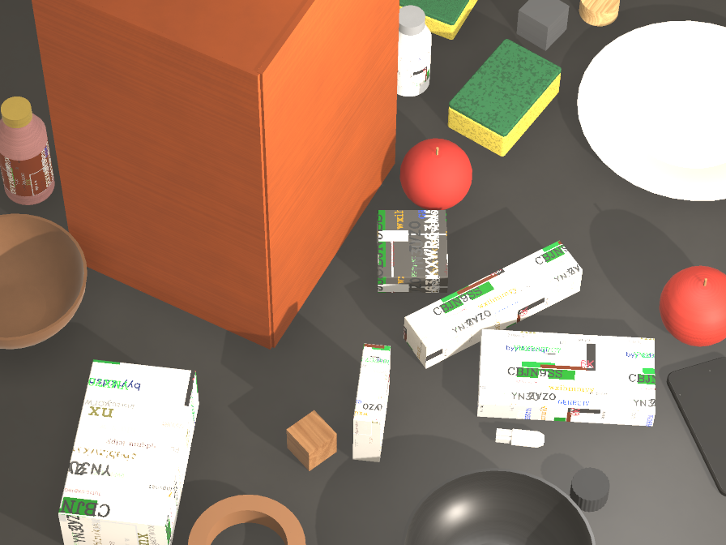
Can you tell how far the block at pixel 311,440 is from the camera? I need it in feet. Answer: 7.6ft.
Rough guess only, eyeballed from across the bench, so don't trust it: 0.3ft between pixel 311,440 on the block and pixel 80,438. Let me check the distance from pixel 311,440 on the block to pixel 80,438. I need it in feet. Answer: 0.7ft.
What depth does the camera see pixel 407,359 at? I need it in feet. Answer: 7.9ft.
